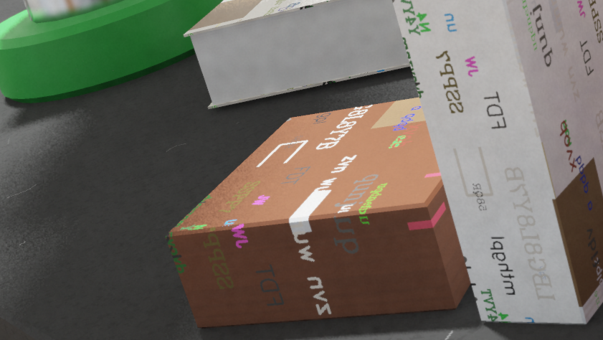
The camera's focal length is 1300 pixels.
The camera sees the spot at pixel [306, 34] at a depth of 51.9 centimetres.
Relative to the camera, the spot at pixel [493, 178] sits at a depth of 27.8 centimetres.
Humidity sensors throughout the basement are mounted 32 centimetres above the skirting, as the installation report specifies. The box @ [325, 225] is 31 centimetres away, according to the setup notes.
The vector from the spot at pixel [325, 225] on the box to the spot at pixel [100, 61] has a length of 35.2 centimetres.
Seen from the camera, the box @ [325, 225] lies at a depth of 31 centimetres.
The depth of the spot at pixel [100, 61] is 63.9 centimetres.
